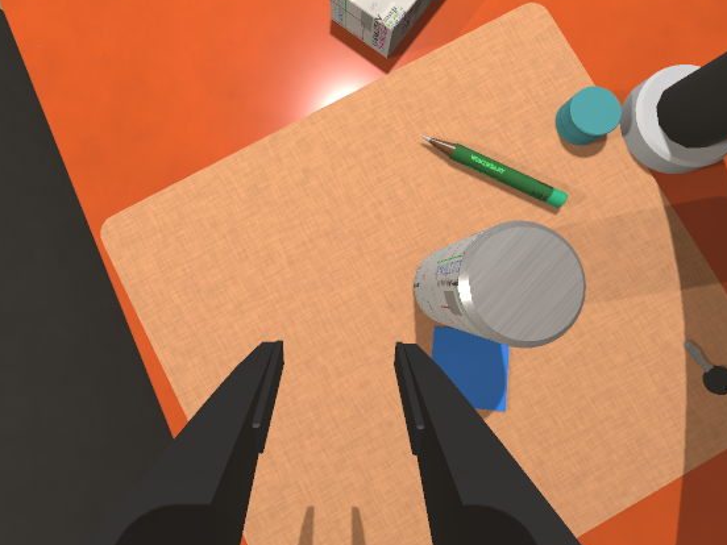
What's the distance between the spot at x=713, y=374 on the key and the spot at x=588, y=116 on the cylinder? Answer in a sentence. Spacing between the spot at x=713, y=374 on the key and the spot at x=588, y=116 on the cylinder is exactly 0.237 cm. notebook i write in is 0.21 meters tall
It looks closer to 0.237 meters, so I'd double-check that 0.237 cm.
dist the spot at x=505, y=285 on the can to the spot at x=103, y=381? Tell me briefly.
Roughly 0.656 meters.
